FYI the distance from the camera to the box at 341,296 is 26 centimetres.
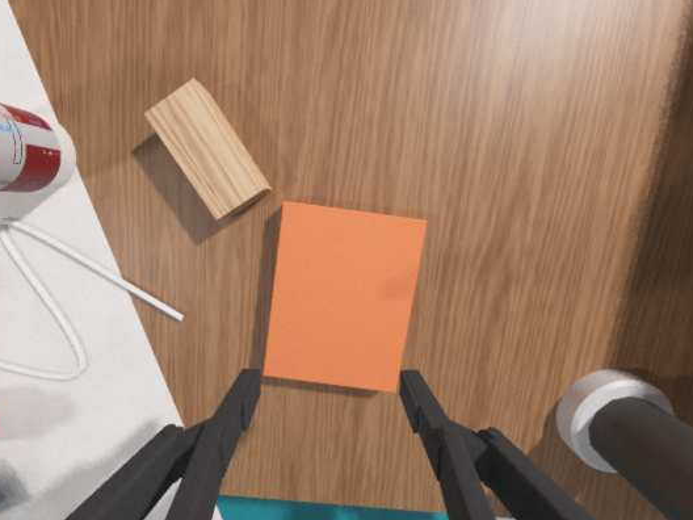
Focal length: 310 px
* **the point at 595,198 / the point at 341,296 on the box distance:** 23.1 centimetres.
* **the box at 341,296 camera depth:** 26 centimetres.
